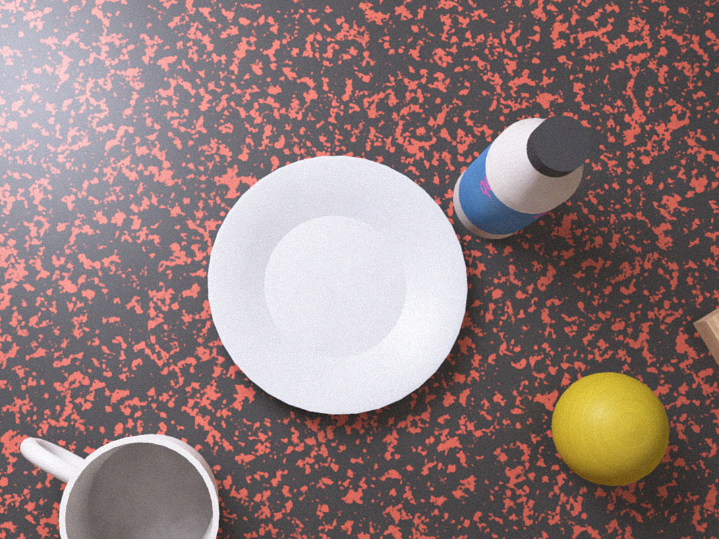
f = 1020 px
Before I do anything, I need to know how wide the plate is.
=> I'd put it at 6.2 inches.
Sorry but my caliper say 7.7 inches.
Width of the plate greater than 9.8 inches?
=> nope
